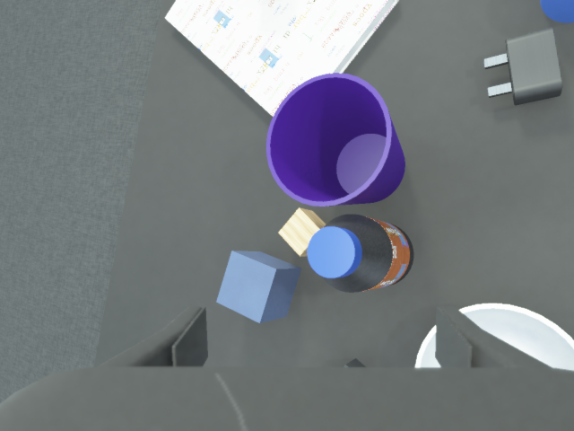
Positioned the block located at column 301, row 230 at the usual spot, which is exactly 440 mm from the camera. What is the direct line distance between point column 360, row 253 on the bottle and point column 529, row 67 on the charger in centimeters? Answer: Roughly 22 centimetres
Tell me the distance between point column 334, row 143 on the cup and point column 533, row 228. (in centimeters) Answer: Roughly 20 centimetres
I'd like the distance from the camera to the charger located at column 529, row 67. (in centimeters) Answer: Roughly 36 centimetres
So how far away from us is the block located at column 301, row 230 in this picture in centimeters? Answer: 44 centimetres
